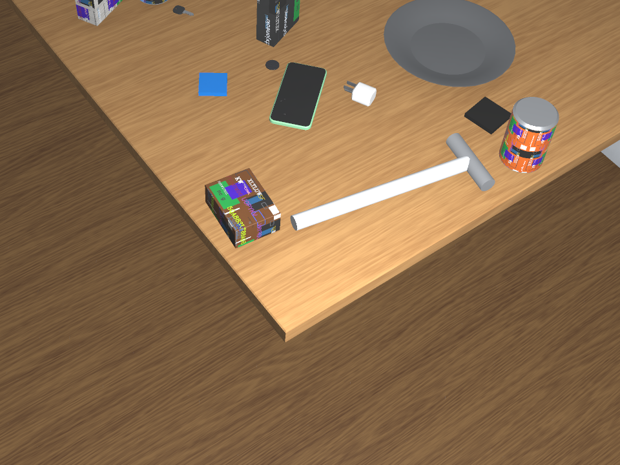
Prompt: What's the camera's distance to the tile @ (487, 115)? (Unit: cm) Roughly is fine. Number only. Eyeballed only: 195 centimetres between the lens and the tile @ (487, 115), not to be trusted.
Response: 166

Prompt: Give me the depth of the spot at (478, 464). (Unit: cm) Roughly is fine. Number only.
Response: 226

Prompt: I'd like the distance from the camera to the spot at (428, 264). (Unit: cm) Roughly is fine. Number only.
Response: 260

